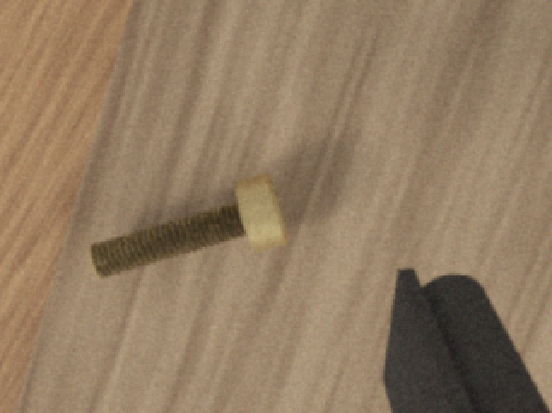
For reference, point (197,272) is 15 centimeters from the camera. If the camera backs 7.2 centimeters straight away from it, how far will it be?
22.2 centimeters.
